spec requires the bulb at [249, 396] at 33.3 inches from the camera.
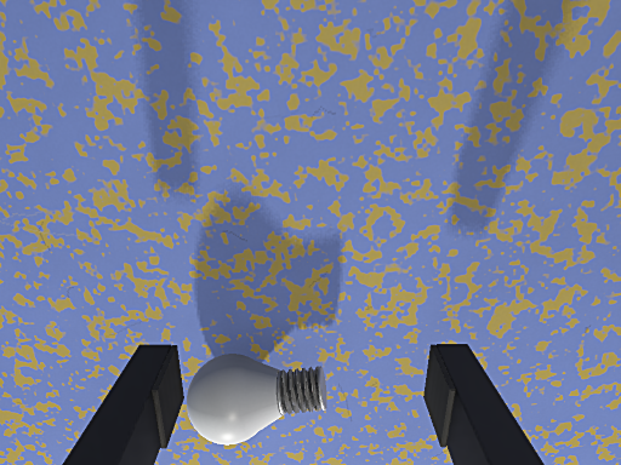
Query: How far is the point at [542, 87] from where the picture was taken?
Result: 3.8 inches
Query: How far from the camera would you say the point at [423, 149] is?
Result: 4.1 inches
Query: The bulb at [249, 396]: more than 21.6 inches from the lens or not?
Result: nope
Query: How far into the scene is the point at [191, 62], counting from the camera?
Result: 3.8 inches
